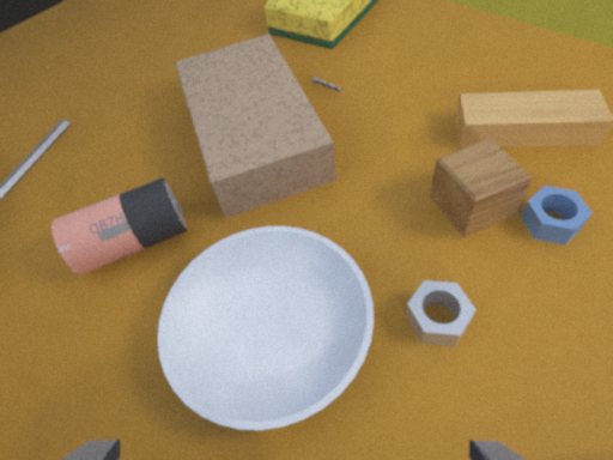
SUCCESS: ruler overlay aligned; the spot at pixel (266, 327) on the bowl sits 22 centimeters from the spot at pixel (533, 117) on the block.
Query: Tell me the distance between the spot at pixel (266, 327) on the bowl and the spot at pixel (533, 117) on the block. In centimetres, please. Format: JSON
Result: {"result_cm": 22}
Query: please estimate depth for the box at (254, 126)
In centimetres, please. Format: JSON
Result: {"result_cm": 29}
